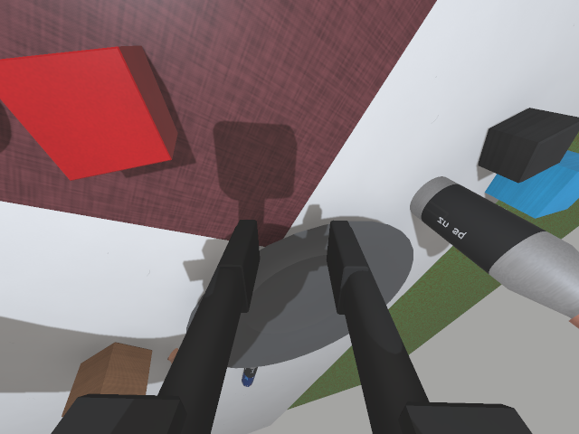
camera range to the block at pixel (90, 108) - 7 cm.
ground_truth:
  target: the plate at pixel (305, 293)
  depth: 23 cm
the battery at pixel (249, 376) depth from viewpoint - 29 cm.
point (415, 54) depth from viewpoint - 12 cm.
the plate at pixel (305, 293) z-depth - 23 cm.
